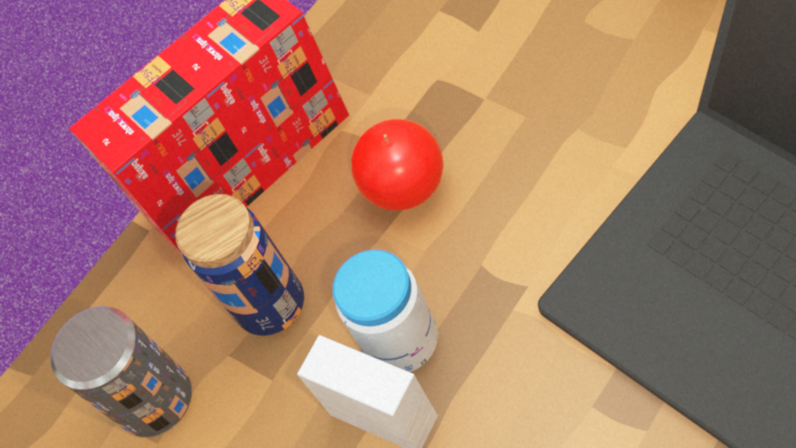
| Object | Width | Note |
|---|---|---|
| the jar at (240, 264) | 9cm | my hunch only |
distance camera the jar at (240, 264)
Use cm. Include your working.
Actual span ≈ 6.0 cm
Endpoints: (208, 287), (273, 242)
Span in the image = √((273 - 208)² + (287 - 242)²) = 79 px
Focal length ≈ 1130 px
Depth = focal length · actual span / span in the image = 1130 · 6.0 / 79 = 85.8 cm
